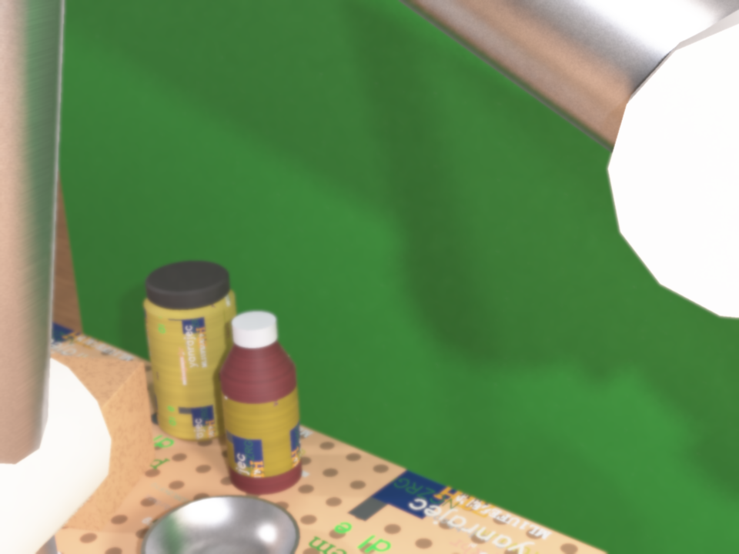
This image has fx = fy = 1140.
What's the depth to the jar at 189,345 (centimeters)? 83.6
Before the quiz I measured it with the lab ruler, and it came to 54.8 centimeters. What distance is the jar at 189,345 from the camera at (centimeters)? 54.8
